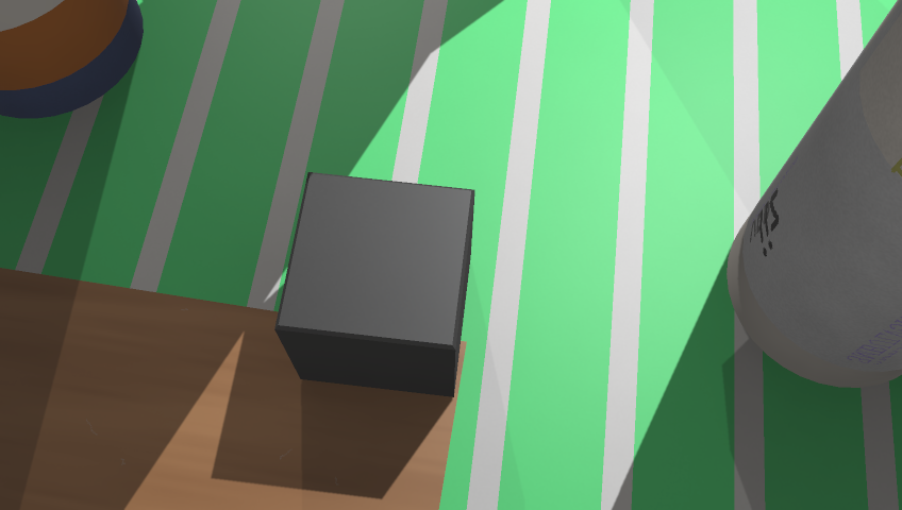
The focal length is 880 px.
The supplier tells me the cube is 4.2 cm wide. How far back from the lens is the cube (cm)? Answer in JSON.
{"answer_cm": 20.6}
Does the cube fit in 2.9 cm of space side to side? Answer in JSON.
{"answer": false}
